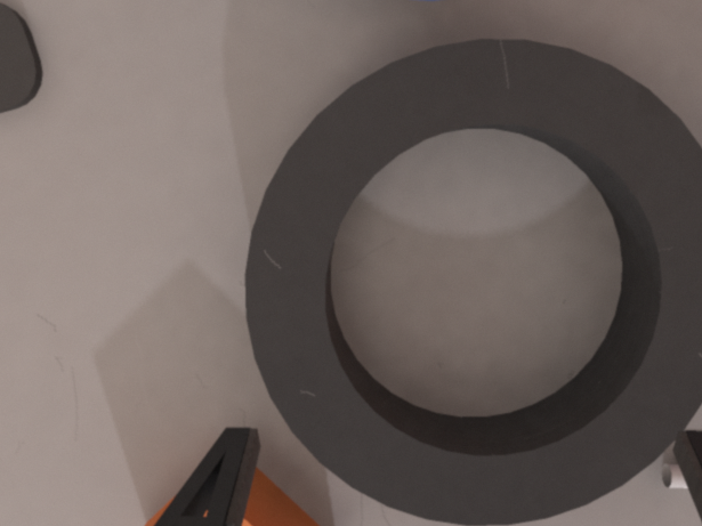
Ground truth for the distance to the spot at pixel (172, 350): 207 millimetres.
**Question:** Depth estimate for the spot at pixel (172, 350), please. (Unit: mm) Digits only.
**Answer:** 207

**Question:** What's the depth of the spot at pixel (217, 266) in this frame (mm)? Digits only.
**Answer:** 203

